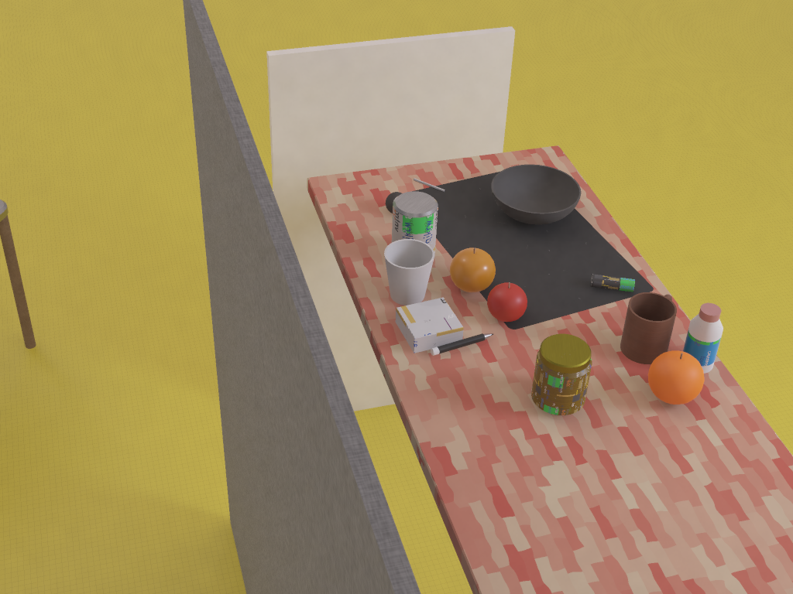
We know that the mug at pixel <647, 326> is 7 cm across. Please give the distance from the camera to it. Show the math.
Actual size = 7.0 cm (as stated)
Edge pixels: (625, 323), (671, 332)
Size in pixels = √((671 − 625)² + (332 − 323)²) = 47 px
Focal length ≈ 1150 px
Depth = focal length × actual size / size in pixels = 1150 × 7.0 / 47 = 171.3 cm
